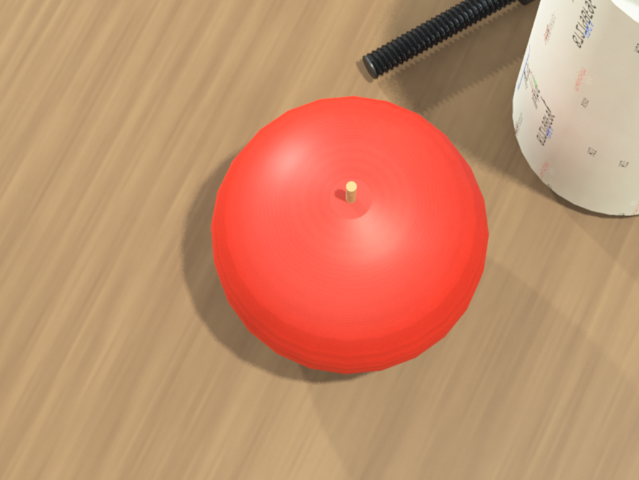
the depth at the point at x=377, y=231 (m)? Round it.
0.41
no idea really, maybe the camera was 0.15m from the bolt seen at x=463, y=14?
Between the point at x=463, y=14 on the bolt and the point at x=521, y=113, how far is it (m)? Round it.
0.04
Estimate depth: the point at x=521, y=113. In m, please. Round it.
0.46
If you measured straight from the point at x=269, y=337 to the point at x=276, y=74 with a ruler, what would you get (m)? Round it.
0.1
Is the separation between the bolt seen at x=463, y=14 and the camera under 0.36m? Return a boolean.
False
